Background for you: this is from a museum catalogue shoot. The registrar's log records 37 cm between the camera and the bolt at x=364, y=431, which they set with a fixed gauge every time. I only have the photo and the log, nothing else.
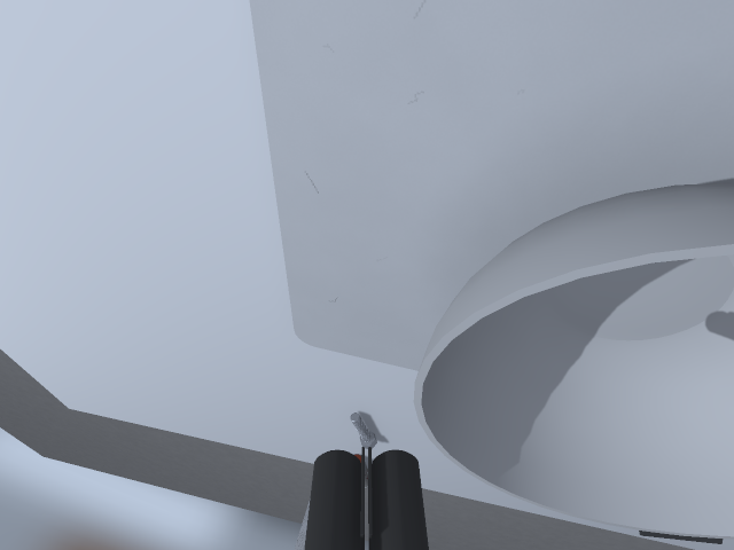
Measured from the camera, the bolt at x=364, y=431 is 37 cm away.
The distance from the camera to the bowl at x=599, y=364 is 23.2 cm.
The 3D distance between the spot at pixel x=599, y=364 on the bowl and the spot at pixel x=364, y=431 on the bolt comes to 20.6 cm.
